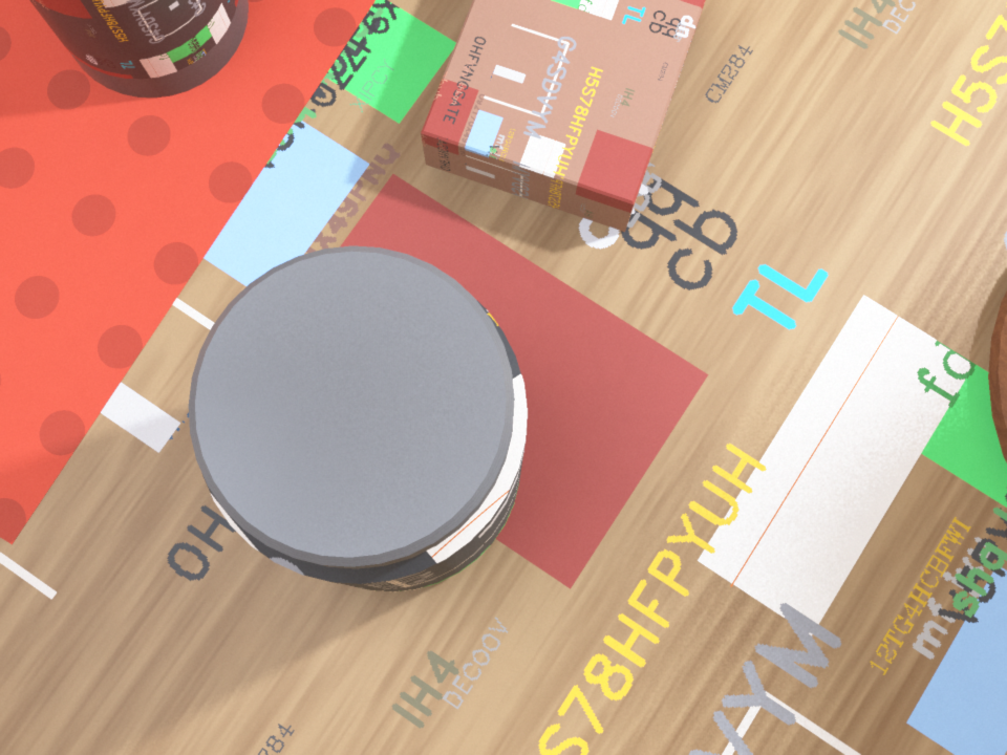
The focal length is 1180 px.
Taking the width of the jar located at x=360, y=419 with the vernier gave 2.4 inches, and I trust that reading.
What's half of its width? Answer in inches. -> 1.2 inches
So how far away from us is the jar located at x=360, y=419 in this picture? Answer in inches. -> 8.1 inches
